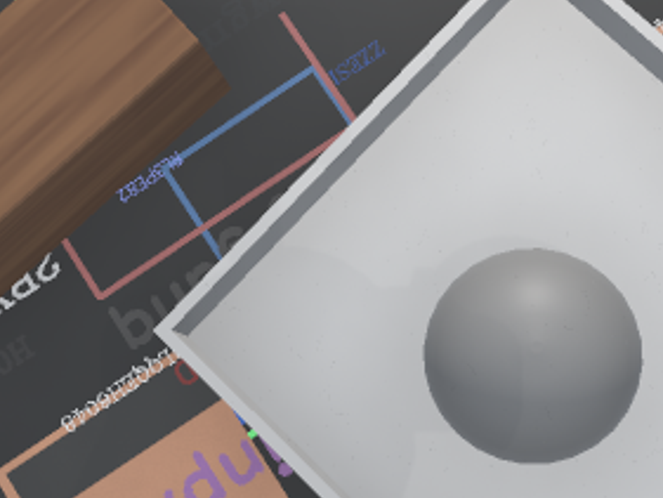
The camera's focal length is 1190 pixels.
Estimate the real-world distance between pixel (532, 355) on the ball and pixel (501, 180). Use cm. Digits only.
9.4
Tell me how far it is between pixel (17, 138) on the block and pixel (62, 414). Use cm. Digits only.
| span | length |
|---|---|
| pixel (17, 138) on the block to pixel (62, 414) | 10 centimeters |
10
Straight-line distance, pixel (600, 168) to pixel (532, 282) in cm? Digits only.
8.1
